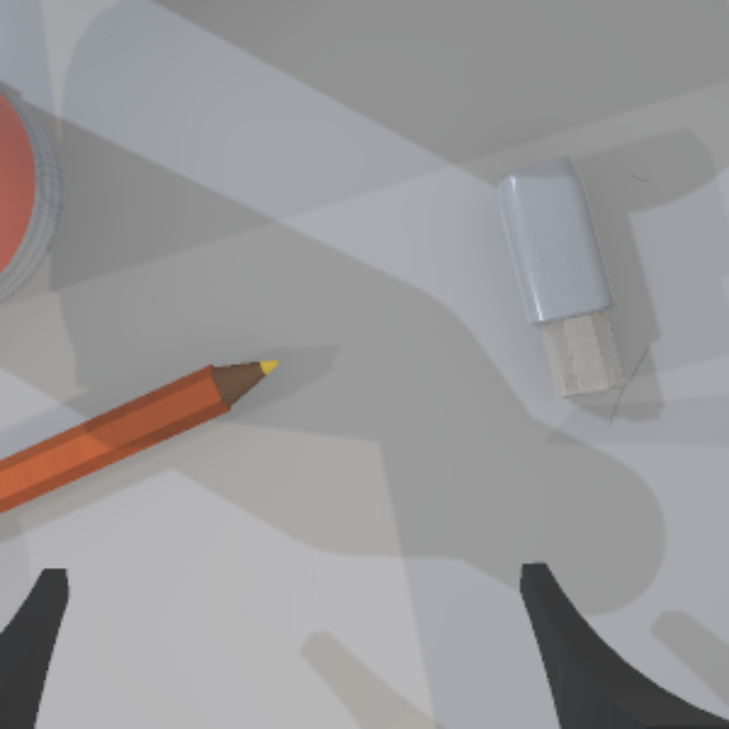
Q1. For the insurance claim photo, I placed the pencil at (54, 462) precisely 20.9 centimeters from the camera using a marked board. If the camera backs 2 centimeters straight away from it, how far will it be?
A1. 22.9 centimeters

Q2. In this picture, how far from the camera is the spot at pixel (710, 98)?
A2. ~21 centimeters

